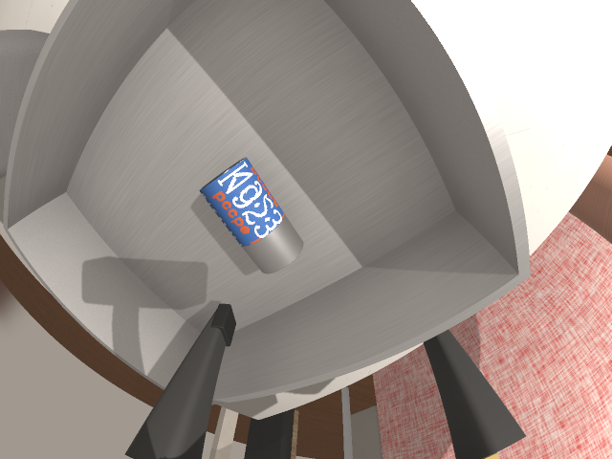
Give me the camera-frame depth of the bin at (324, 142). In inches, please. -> 4.3 inches
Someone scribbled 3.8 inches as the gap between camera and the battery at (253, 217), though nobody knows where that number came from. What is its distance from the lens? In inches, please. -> 4 inches
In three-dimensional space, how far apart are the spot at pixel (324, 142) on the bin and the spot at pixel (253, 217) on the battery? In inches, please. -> 1.9 inches
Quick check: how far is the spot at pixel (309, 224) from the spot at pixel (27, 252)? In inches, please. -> 7.1 inches
